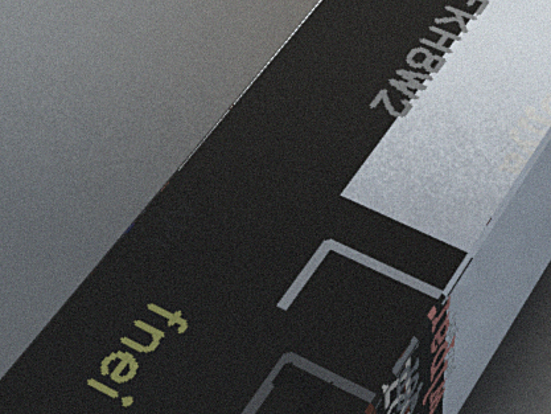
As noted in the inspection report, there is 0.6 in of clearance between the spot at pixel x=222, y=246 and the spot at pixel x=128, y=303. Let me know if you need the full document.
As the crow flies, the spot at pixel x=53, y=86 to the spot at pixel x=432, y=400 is 4.2 in.
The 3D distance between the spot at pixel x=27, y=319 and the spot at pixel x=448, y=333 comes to 3.1 in.
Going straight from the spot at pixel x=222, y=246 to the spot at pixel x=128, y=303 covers 0.6 in.
